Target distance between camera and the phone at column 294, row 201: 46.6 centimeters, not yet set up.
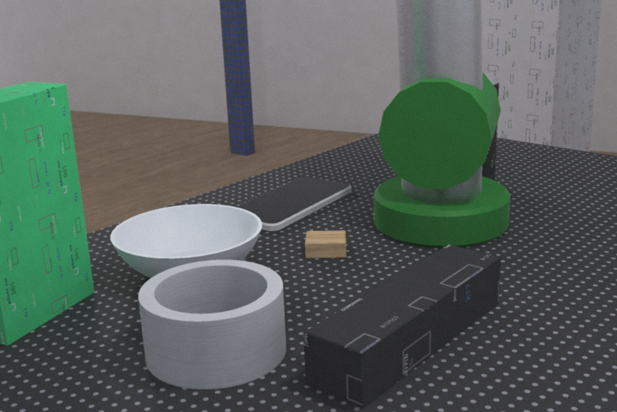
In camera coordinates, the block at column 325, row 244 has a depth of 70.6 centimeters.
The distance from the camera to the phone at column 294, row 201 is 83.3 centimeters.
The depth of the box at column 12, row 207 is 56.9 centimeters.
